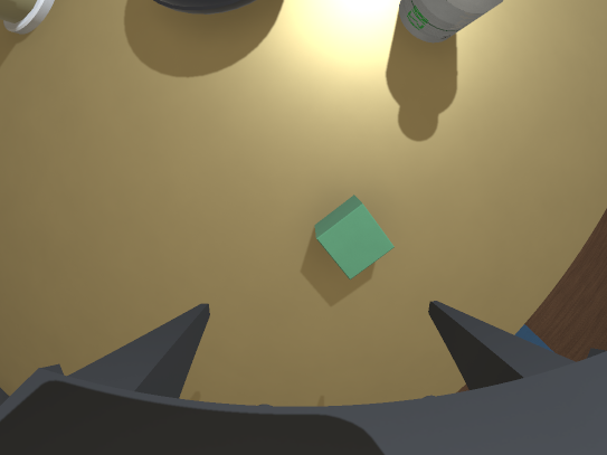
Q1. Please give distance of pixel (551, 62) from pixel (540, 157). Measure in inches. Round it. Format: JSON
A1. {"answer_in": 4}

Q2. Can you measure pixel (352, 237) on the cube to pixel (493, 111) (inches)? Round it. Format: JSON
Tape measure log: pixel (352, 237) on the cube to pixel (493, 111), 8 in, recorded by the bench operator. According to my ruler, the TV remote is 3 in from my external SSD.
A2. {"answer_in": 8}

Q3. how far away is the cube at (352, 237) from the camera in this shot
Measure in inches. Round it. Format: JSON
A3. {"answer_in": 10}

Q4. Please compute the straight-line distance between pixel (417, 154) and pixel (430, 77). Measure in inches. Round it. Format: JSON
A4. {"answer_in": 3}

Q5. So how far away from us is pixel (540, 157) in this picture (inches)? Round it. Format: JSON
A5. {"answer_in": 11}

